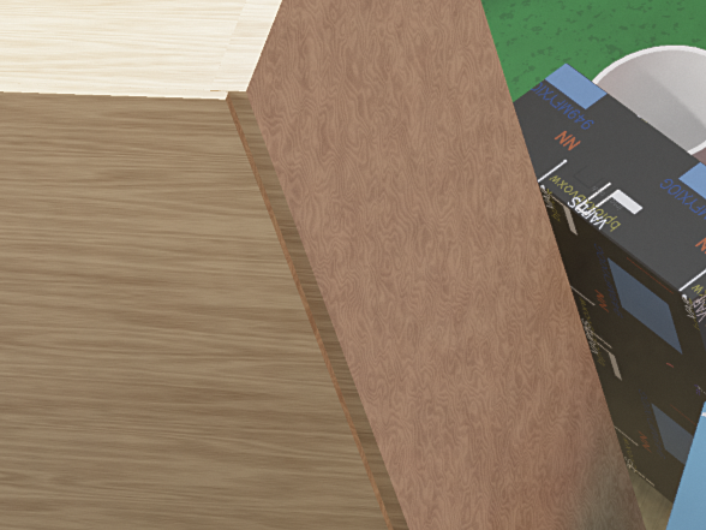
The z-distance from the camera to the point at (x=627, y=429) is 6.8 feet.
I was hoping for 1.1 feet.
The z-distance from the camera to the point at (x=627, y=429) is 6.8 feet.
